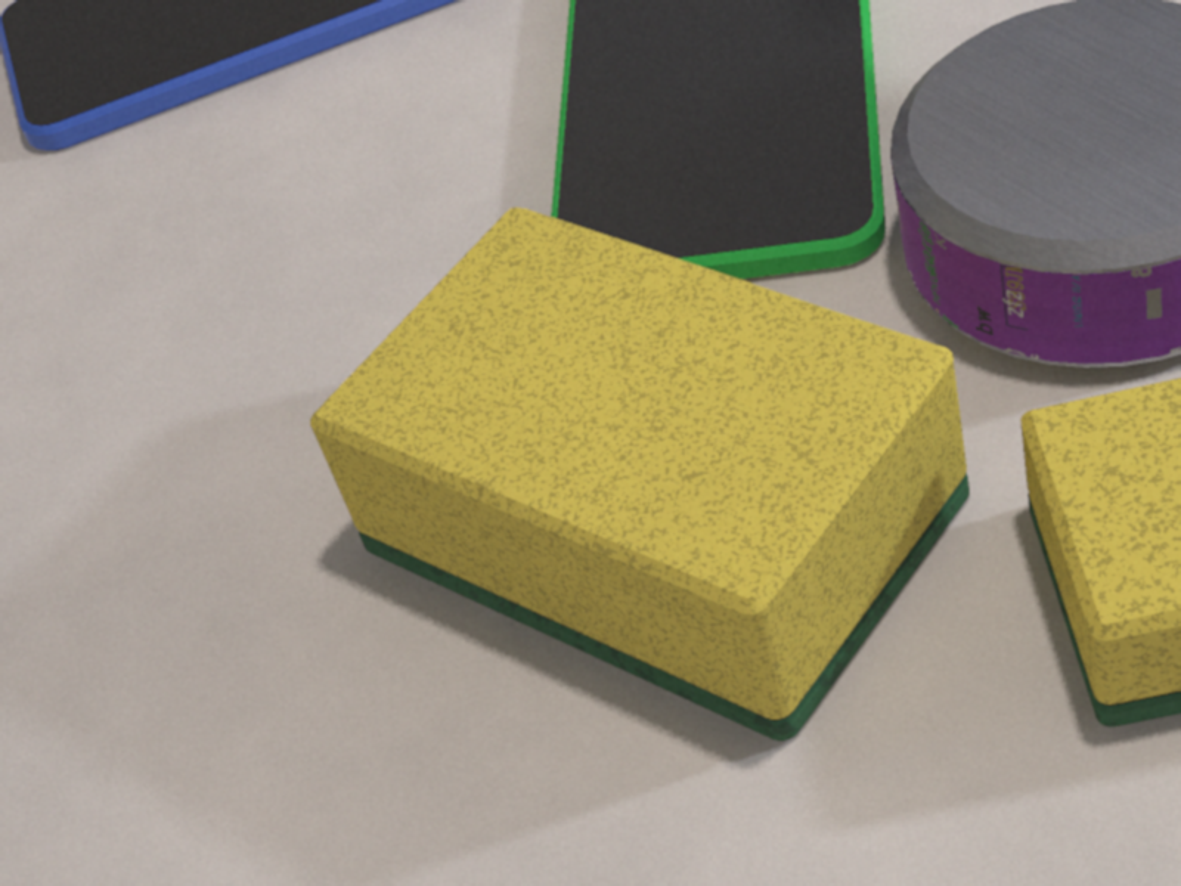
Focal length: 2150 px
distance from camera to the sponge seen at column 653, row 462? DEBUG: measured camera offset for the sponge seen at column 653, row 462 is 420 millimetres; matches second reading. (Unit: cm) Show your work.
Distance = 42.0 cm (from the question)
Answer: 42.0 cm
